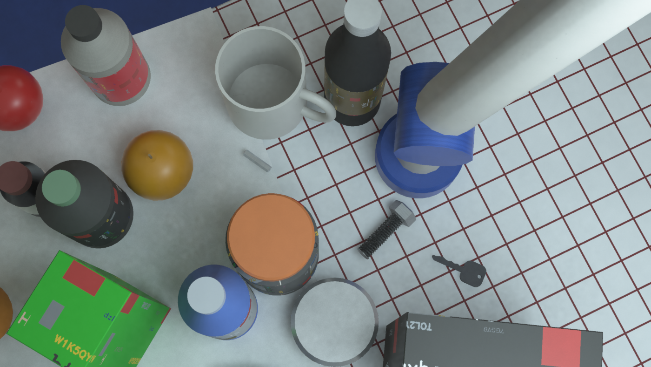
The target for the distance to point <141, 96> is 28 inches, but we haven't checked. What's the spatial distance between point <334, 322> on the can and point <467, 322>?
8 inches.
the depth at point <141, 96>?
36.2 inches.
